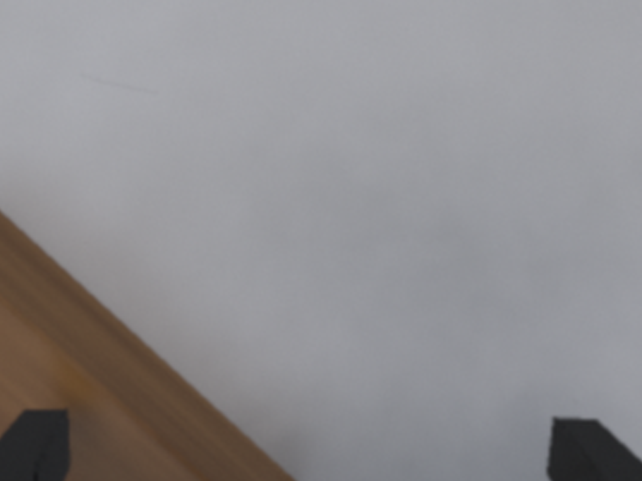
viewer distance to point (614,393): 18 cm
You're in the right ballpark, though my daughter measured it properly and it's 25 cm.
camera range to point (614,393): 25 cm
